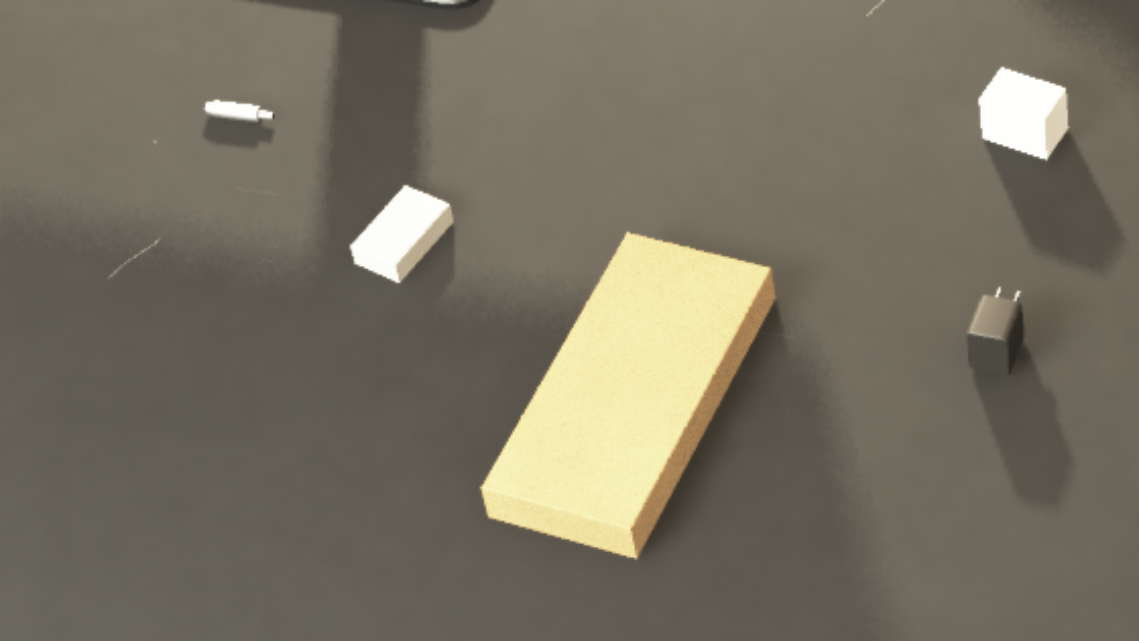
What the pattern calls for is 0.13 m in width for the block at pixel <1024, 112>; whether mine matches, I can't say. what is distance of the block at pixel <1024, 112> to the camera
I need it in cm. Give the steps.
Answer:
True size ≈ 6.4 cm
Edge pixels: (980, 98), (1067, 128)
Apparent size = √((1067 − 980)² + (128 − 98)²) = 92 px
Focal length ≈ 3770 px
Distance = focal length × true size / apparent size = 3770 × 6.4 / 92 = 262.3 cm
